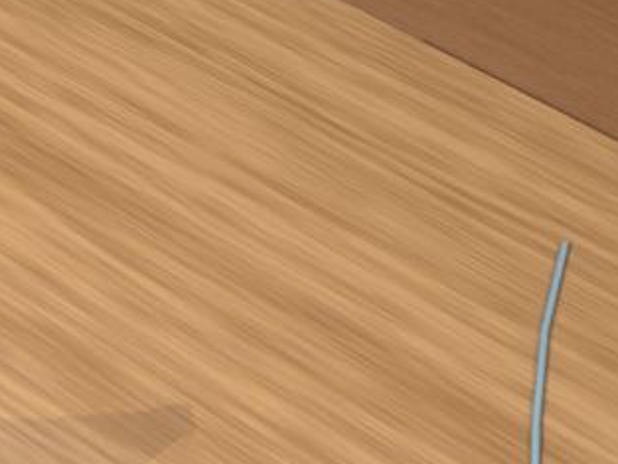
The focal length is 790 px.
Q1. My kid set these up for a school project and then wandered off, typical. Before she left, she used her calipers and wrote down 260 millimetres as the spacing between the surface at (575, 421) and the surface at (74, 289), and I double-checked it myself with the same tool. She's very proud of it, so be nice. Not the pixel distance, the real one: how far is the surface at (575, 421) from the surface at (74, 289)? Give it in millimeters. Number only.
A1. 260

